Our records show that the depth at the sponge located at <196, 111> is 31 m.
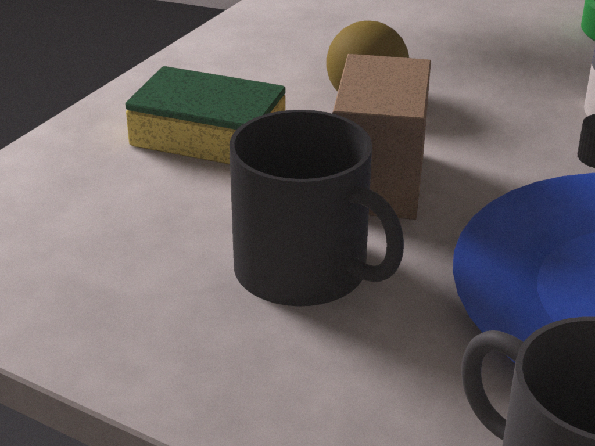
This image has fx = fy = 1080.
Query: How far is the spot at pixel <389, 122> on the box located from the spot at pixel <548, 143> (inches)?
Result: approximately 7.2 in
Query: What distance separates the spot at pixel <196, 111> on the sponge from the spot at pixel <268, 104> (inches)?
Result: approximately 2.1 in
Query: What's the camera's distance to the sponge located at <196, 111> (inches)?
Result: That 31 m doesn't fit this picture. I'd estimate 31.1 in.
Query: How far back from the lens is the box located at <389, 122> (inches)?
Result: approximately 27.6 in
